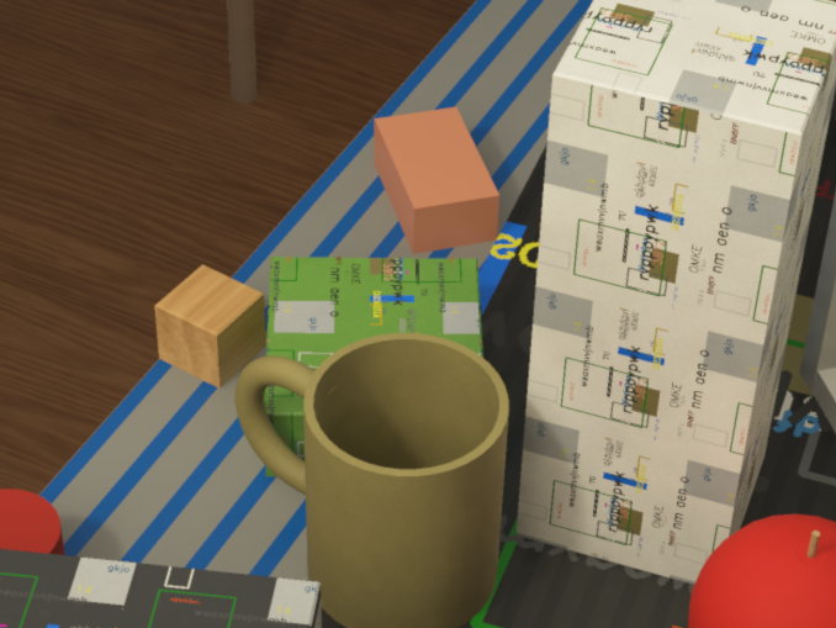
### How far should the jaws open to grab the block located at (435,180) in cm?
4

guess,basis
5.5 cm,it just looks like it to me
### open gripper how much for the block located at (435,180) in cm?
4

